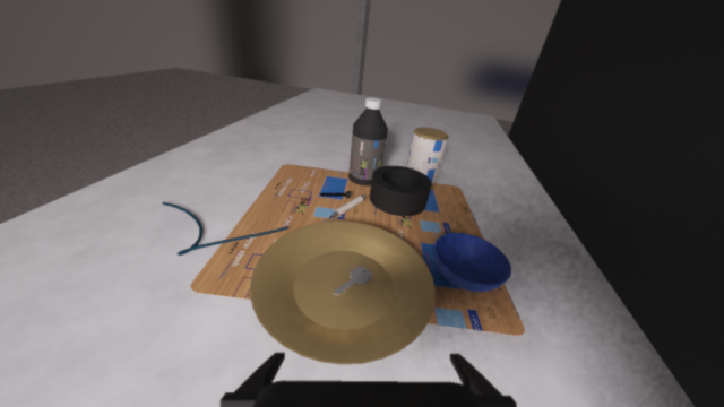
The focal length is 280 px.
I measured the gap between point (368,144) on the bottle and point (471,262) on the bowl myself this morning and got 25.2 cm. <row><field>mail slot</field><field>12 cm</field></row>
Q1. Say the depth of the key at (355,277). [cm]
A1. 32.7 centimeters.

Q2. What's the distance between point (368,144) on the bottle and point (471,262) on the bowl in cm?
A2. I'll go with the given 25.2 centimeters.

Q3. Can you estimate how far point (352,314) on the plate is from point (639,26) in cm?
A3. Straight line: 75.2 centimeters.

